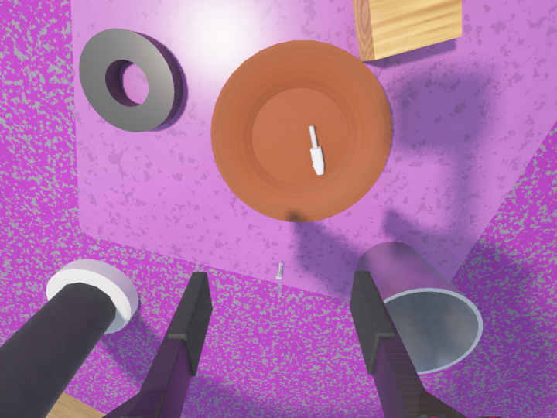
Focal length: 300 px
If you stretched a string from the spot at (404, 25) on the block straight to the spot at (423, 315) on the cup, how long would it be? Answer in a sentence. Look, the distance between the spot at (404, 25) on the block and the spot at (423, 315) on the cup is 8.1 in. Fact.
I'll go with the given 8.1 in.
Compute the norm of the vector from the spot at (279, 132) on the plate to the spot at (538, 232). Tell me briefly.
Straight line: 8.8 in.
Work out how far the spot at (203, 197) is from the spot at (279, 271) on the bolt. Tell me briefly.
3.6 in
